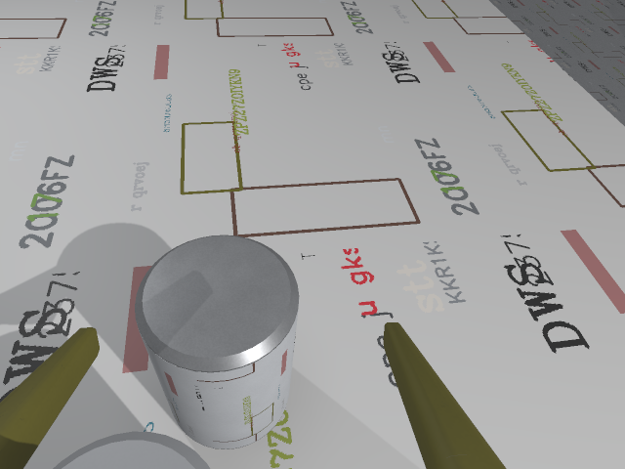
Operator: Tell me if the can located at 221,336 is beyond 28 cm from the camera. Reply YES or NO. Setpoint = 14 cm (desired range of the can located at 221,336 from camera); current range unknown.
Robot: NO
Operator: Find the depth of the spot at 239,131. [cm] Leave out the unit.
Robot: 47
